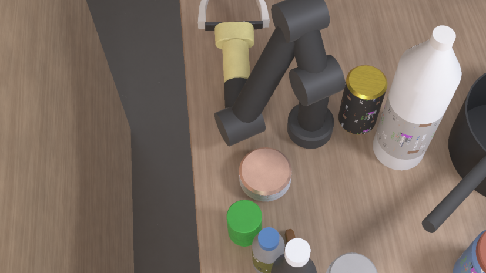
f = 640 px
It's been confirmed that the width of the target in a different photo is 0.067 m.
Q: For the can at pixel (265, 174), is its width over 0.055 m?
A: yes
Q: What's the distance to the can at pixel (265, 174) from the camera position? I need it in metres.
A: about 1.015 m
